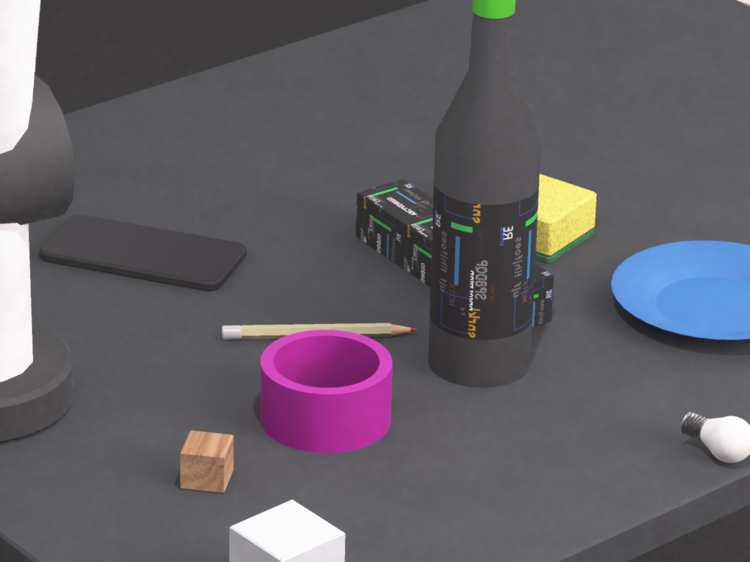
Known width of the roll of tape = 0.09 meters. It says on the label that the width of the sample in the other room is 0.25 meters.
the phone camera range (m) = 2.47
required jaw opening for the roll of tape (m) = 0.09
